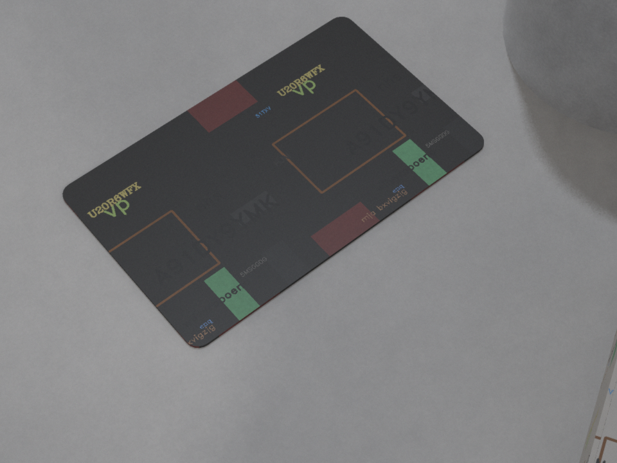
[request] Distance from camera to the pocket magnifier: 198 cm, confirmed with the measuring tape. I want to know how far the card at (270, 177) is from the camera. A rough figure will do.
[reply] Around 28 cm
